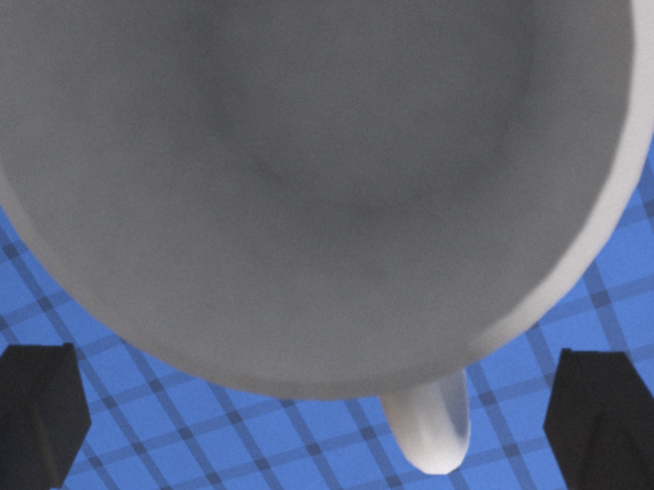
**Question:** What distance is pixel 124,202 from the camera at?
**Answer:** It's about 104 mm away.

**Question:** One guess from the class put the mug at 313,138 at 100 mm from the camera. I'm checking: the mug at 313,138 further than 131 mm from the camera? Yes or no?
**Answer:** yes

